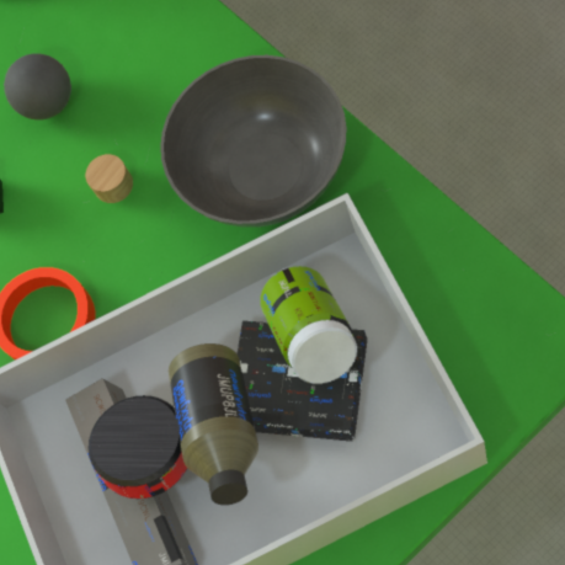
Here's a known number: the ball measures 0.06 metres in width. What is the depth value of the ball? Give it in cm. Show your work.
Actual span ≈ 6.0 cm (your figure)
Opposite edges: (4, 86), (70, 86)
Span in the image = 70 - 4 = 66 px
Focal length ≈ 1300 px
Depth = focal length · actual span / span in the image = 1300 · 6.0 / 66 = 118.2 cm
